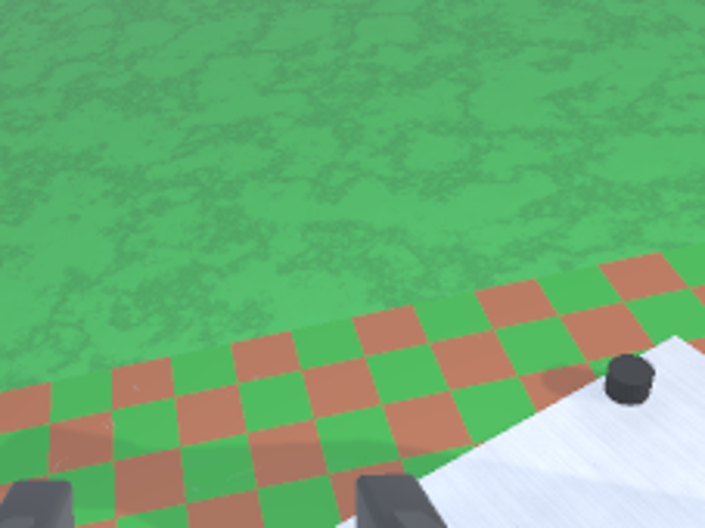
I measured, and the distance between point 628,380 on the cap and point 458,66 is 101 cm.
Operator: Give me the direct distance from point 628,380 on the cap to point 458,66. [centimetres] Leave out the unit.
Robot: 101
